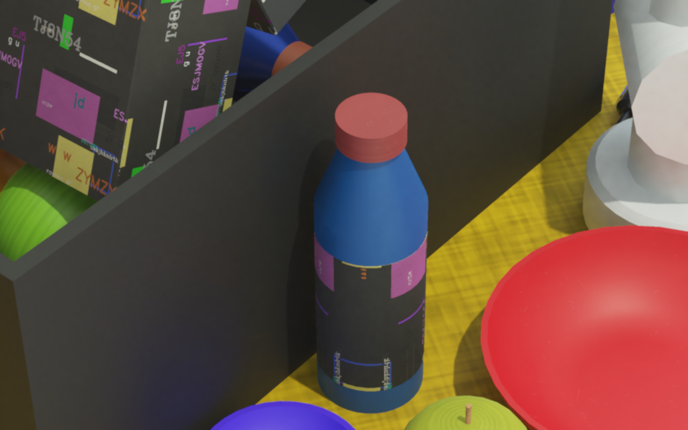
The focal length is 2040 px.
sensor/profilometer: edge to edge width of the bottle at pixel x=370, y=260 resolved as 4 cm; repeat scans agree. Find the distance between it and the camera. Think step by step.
Actual size = 4.0 cm (as stated)
Endpoints: (314, 253), (426, 253)
Size in the image = 426 − 314 = 112 px
Depth = focal length × actual size ÷ size in the image = 2040 × 4.0 ÷ 112 = 72.9 cm
